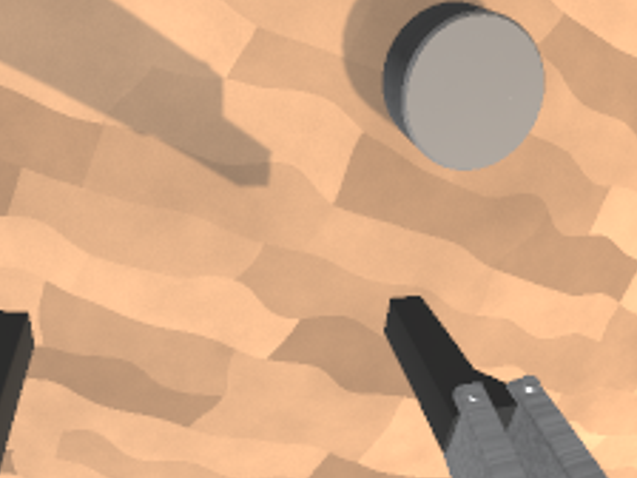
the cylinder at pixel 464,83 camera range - 7 inches
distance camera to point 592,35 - 8 inches
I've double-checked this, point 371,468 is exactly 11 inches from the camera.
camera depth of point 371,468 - 11 inches
